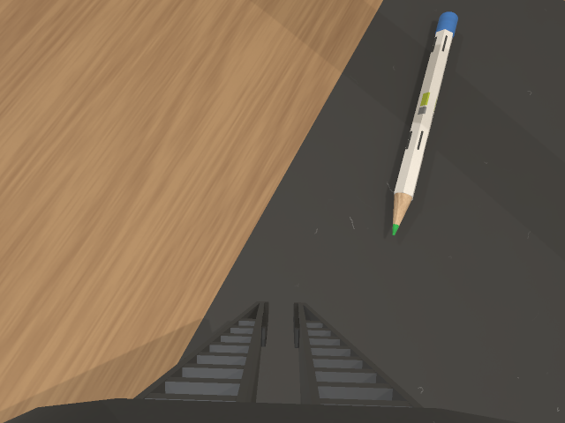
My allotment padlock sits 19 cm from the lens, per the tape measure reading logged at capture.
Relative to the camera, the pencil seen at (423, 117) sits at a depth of 21.3 cm.
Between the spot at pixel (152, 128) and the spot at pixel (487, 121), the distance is 18.1 cm.
